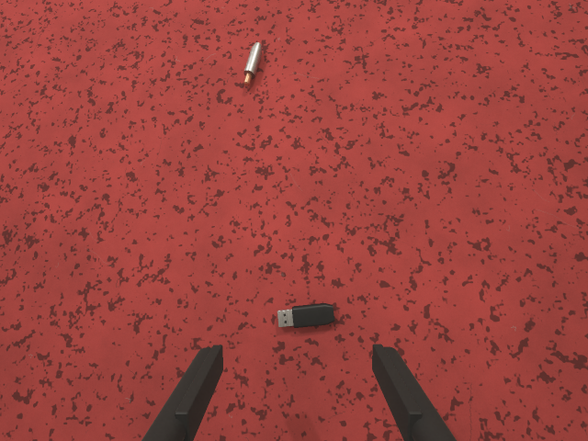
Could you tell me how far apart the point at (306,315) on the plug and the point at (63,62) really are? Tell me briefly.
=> I get 0.367 metres.
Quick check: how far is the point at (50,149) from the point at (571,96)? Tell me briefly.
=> I get 0.491 metres.
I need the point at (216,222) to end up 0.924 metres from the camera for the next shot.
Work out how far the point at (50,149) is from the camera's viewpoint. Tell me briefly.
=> About 0.24 metres from the camera.
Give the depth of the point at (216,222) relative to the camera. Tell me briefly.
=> Estimated at 0.212 metres.
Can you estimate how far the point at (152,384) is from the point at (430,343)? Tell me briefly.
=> The distance is about 0.219 metres.
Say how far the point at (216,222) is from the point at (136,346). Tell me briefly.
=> About 0.12 metres, straight-line.
